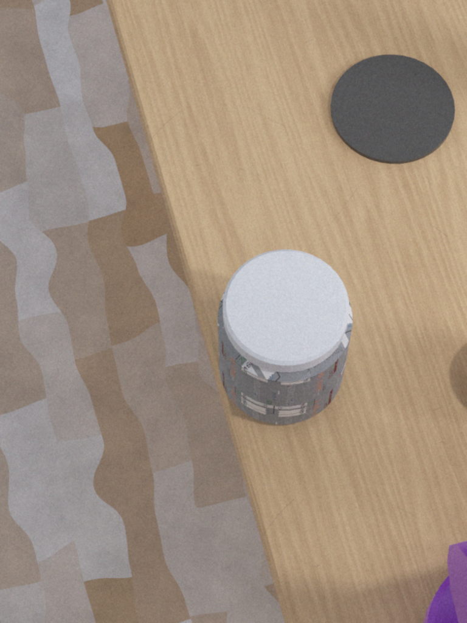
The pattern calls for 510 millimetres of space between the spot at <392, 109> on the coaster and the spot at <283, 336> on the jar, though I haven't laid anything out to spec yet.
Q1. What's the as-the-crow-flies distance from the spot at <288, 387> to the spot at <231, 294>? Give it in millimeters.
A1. 65

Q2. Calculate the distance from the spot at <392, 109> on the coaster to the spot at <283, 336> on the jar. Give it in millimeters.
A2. 249

